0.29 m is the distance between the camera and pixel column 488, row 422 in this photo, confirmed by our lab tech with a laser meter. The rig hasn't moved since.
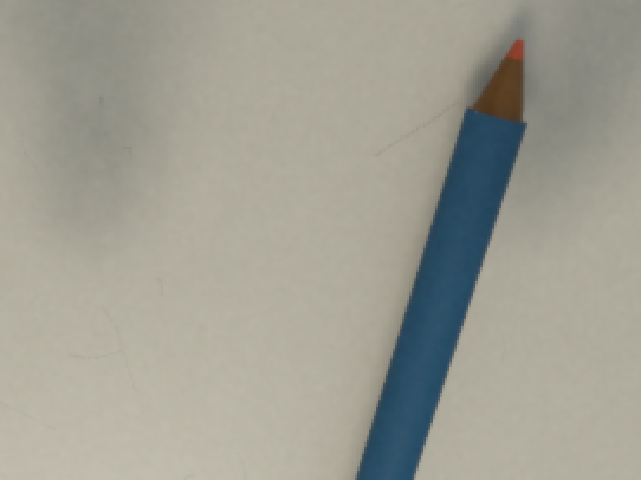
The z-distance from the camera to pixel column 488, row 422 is 0.29 m.
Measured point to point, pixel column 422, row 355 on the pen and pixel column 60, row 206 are 0.097 m apart.
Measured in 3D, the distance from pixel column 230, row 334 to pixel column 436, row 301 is 0.053 m.
